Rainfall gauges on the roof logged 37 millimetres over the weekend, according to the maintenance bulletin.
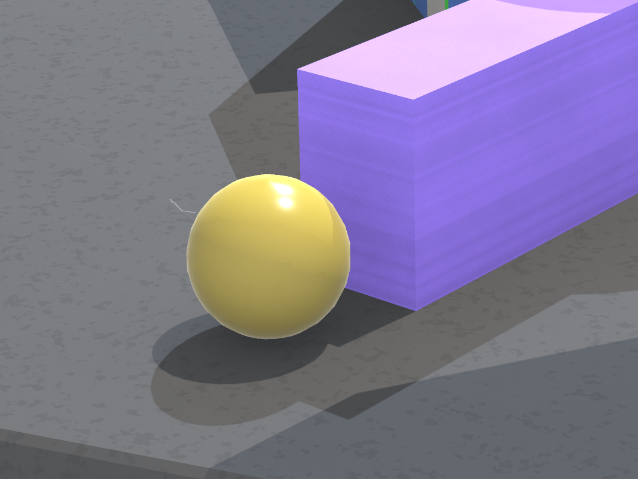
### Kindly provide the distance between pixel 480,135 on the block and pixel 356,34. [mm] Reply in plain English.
206 millimetres or so.

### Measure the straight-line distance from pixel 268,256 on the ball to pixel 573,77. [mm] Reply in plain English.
112 millimetres

